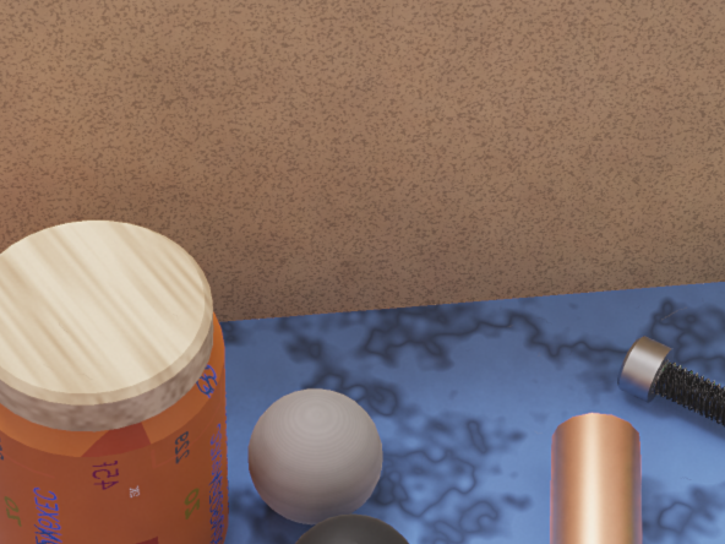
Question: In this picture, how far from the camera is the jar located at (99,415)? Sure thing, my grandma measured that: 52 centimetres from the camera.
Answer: 52 centimetres

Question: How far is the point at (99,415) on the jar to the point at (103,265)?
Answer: around 4.6 centimetres

